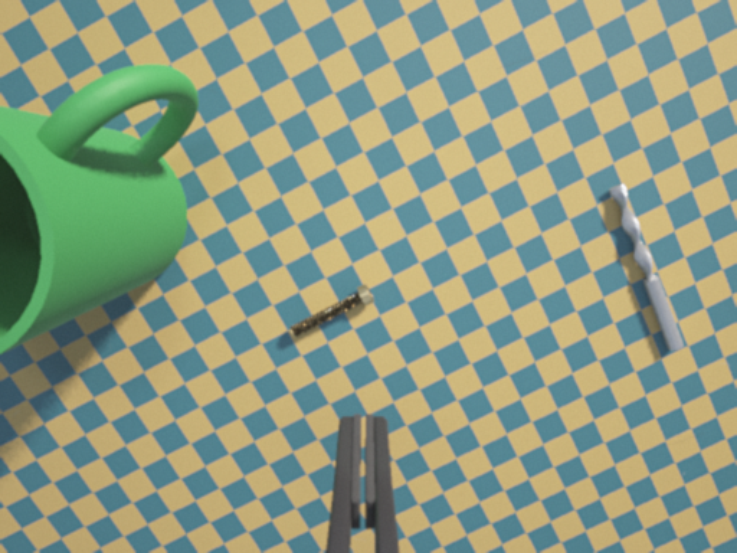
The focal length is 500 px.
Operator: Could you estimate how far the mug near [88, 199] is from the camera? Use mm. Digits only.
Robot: 139
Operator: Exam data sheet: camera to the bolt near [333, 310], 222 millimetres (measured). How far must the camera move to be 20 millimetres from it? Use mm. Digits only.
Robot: 202
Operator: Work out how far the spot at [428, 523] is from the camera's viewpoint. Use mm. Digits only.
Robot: 251
